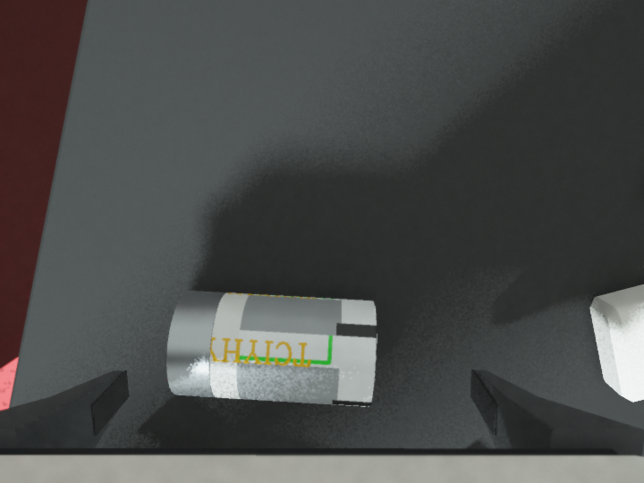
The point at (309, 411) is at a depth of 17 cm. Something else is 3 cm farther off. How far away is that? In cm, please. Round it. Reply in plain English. That would be 20 cm.
